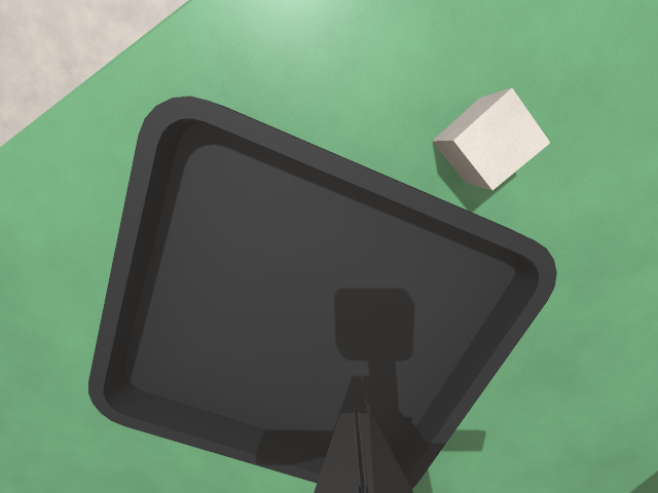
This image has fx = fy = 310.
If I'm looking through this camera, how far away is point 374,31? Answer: around 0.129 m
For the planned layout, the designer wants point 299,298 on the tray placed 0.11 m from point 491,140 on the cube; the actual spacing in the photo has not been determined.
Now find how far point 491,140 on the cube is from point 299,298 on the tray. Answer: around 0.114 m
